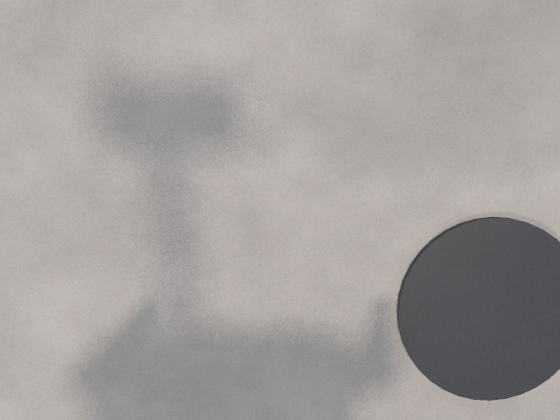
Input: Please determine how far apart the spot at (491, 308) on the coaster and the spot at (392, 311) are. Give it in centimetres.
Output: 4.6 cm
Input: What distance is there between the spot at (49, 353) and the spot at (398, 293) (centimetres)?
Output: 16.8 cm
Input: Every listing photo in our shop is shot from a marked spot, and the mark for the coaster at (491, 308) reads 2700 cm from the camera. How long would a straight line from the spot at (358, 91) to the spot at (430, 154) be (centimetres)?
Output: 4.4 cm
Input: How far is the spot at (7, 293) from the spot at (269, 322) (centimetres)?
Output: 12.4 cm
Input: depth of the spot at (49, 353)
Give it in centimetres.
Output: 26.7 cm
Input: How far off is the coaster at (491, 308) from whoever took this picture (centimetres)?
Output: Roughly 26.5 cm. The 2700 cm figure must have the wrong number or unit.
